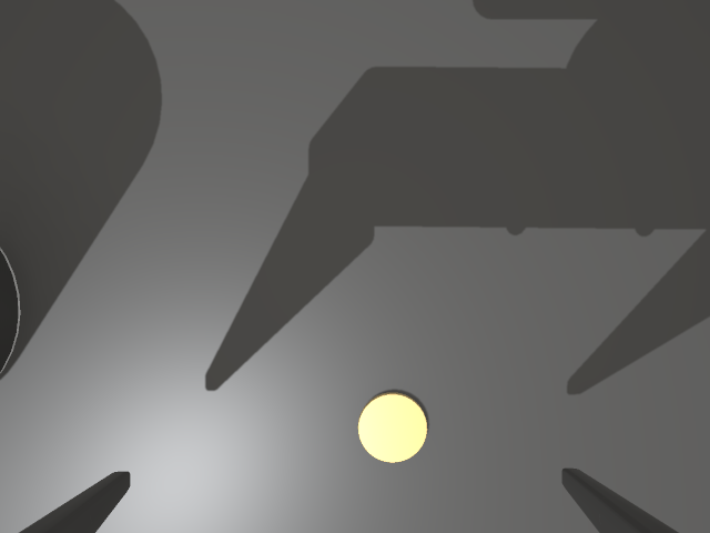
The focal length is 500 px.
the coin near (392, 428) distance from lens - 15.1 cm.
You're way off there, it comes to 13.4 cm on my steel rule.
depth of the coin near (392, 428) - 13.4 cm.
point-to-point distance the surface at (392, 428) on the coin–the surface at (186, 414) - 5.6 cm.
